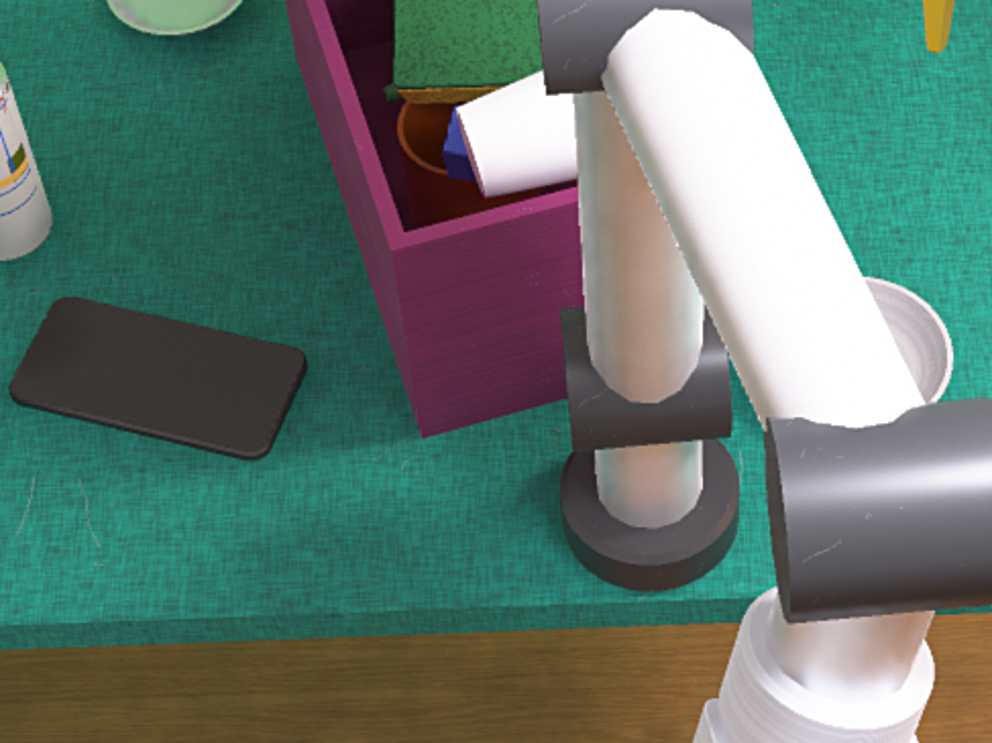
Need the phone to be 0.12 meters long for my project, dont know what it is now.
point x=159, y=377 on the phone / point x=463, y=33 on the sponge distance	0.26 meters
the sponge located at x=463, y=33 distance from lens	1.44 meters
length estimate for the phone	0.16 meters
